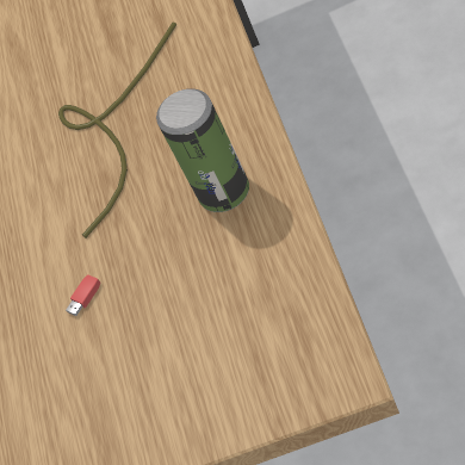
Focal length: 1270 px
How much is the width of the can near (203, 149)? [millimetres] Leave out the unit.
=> 52
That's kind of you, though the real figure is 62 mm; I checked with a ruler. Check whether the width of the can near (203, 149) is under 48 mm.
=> no
